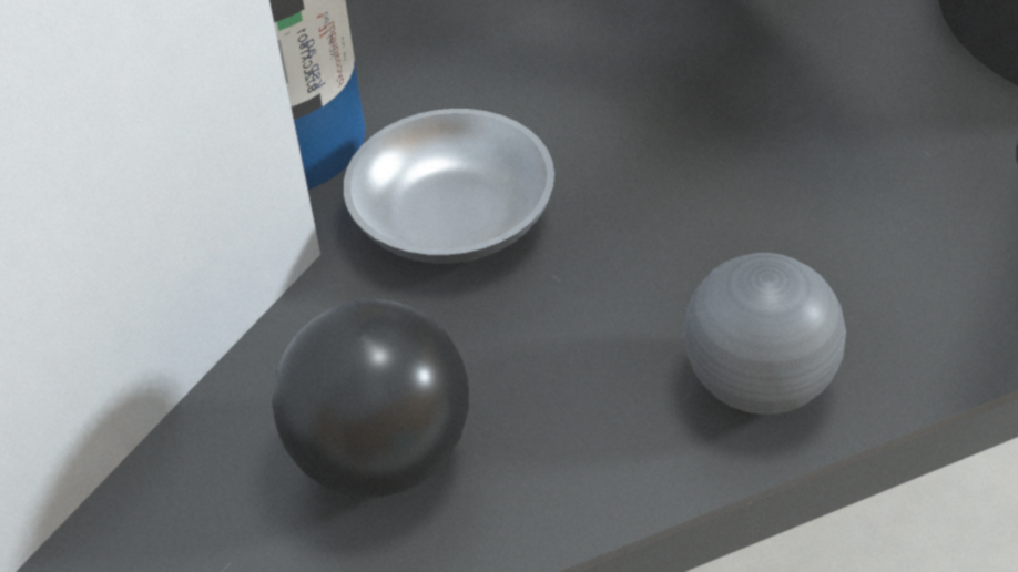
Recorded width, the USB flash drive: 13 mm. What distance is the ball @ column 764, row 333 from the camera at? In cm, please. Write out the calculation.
True size ≈ 5.5 cm
Opposite edges: (684, 333), (845, 333)
Size in the image = 845 - 684 = 161 px
Focal length ≈ 1490 px
Distance from the camera = focal length × true size / size in the image = 1490 × 5.5 / 161 = 50.9 cm
